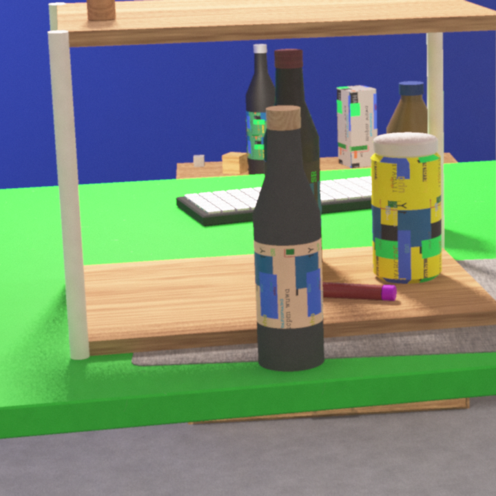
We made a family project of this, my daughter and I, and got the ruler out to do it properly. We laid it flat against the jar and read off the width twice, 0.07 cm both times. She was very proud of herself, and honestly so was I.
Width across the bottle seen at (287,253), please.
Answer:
About 0.06 metres.
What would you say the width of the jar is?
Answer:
That 0.07 cm doesn't fit this picture. I'd estimate 0.07 metres.
